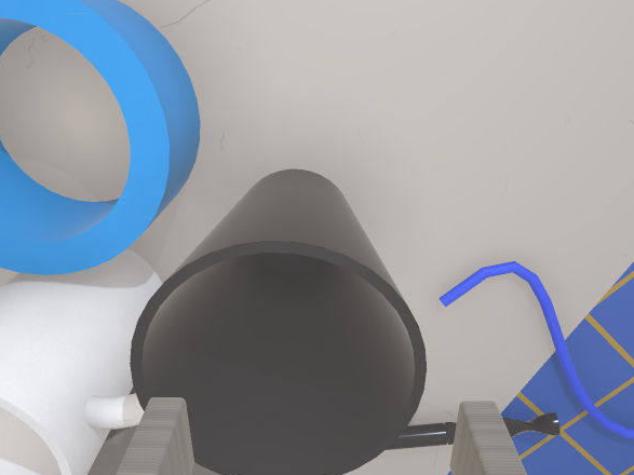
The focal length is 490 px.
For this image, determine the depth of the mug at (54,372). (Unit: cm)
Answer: 15.5
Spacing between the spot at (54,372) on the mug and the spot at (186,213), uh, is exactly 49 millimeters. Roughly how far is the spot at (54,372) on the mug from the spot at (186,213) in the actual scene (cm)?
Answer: 4.9
